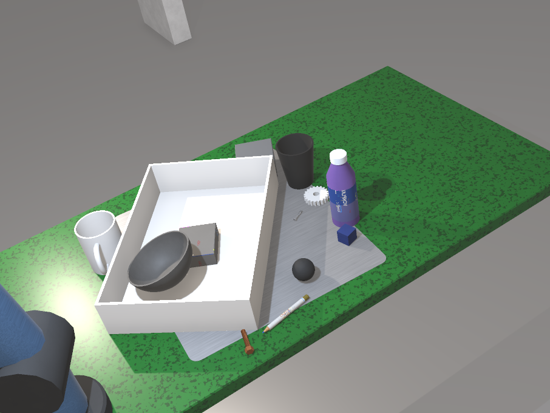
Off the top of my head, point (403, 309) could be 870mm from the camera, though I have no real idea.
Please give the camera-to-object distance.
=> 2002mm
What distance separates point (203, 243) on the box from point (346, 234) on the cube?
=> 265mm
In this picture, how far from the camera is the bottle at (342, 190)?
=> 1184mm
